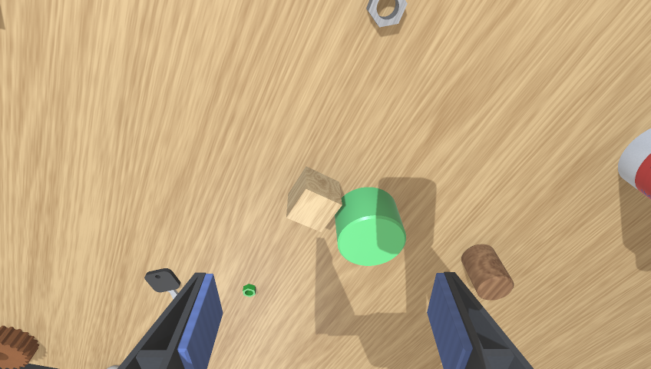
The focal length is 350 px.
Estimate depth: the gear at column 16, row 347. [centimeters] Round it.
30
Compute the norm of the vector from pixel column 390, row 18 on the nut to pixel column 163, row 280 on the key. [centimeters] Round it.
25
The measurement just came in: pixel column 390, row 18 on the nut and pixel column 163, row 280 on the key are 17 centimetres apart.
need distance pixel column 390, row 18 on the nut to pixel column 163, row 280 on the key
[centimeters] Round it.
17
